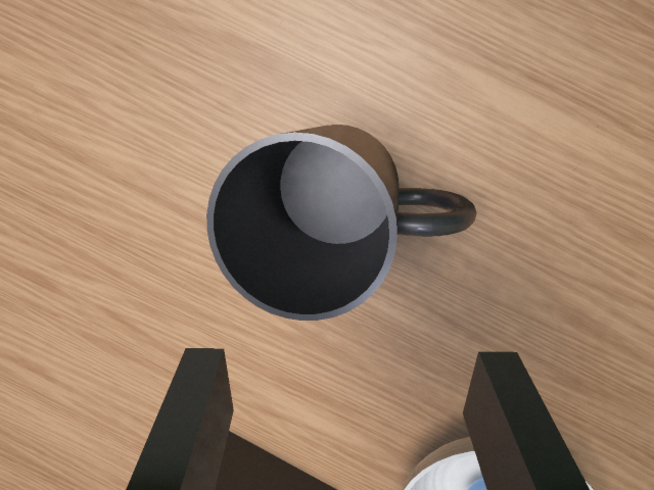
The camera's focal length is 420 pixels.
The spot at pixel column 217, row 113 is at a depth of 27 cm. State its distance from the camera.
27 cm.
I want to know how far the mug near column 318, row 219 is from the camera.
27.6 cm.
